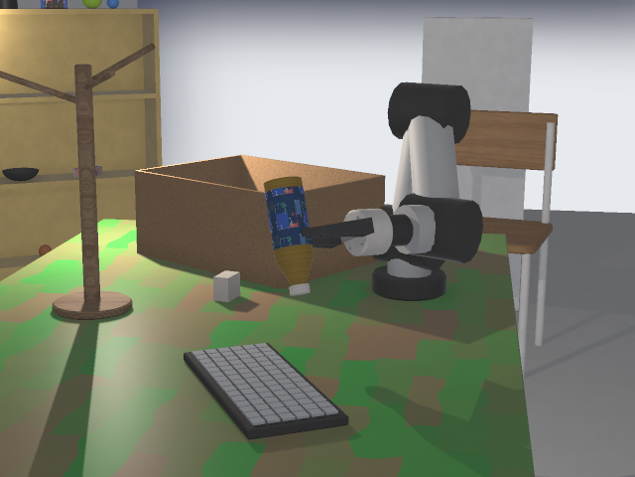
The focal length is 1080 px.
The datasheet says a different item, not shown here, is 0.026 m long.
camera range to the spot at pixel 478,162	3.92 m
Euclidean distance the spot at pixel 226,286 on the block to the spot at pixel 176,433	0.57 m
